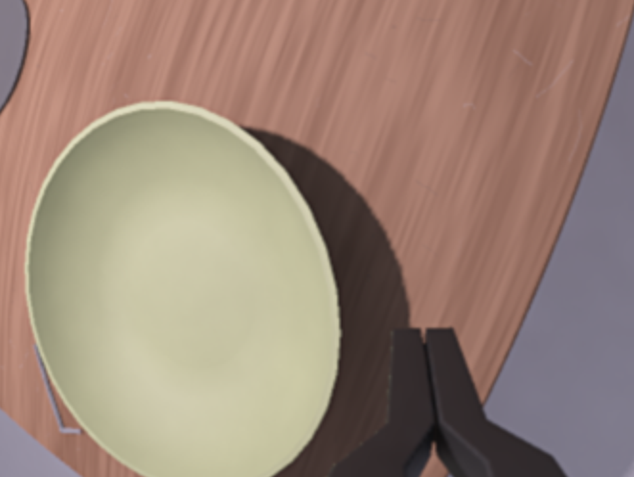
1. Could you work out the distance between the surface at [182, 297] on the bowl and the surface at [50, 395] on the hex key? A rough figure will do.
around 15 centimetres
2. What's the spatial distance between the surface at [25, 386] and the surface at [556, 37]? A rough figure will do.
around 40 centimetres
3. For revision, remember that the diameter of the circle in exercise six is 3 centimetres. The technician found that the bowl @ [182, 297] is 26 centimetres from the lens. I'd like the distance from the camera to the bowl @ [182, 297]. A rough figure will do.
26 centimetres
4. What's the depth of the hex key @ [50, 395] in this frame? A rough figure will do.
around 32 centimetres
